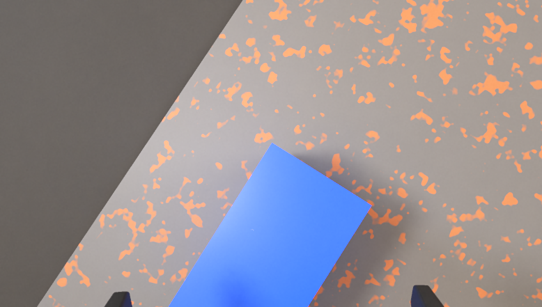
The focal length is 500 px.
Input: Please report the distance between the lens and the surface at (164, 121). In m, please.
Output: Approximately 0.286 m.
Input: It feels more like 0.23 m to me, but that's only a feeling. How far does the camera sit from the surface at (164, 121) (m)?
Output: The depth is 0.286 m.
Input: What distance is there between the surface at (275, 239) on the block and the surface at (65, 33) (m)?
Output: That's roughly 0.191 m.
